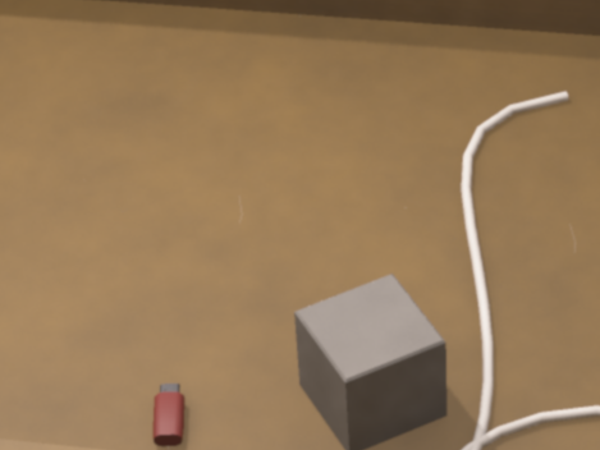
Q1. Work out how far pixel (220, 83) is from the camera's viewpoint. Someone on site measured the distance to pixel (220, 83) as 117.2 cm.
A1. The camera is 117.2 cm from pixel (220, 83).

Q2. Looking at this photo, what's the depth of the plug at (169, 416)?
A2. Depth: 100.8 cm.

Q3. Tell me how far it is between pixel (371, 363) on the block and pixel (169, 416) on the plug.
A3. Straight line: 9.1 cm.

